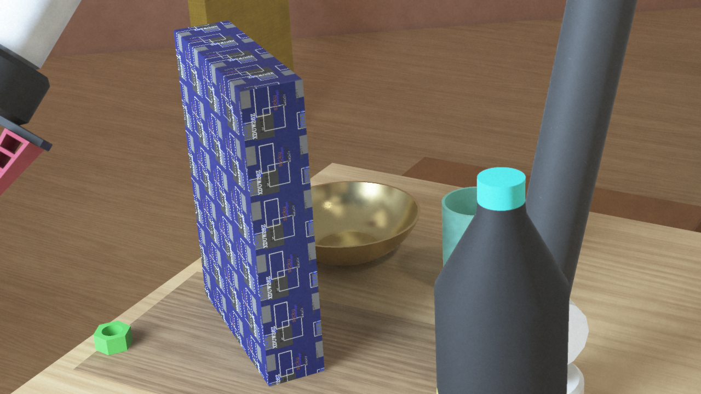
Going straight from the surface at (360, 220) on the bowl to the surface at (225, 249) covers 27.5cm.
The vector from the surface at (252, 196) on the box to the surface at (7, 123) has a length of 25.5cm.
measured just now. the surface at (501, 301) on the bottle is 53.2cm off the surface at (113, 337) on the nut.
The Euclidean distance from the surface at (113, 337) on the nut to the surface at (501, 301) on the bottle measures 53.2cm.
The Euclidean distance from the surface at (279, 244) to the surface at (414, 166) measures 183.9cm.
